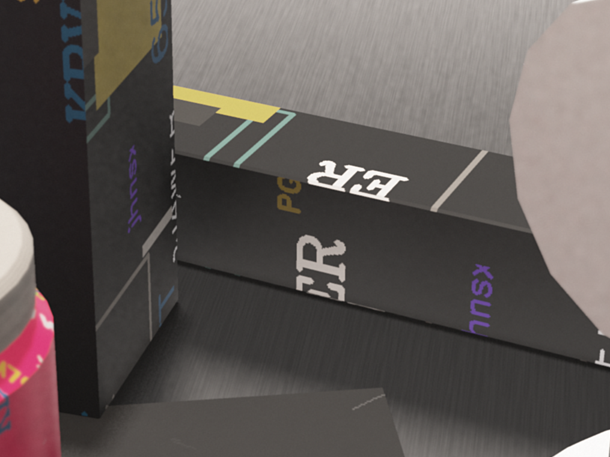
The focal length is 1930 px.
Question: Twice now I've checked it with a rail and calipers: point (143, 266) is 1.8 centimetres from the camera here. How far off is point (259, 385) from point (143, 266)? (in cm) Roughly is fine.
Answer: 5 centimetres

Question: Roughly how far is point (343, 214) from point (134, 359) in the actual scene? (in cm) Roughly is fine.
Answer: 7 centimetres

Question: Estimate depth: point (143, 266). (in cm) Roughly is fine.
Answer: 1.8 centimetres can't be right. It looks like about 53 centimetres.

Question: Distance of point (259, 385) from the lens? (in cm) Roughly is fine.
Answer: 53 centimetres

